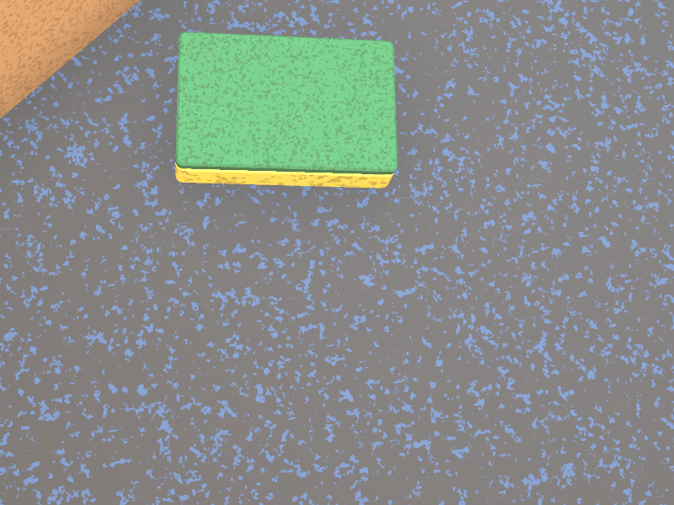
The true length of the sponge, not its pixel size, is 0.1 metres.
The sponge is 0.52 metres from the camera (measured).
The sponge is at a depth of 0.52 metres.
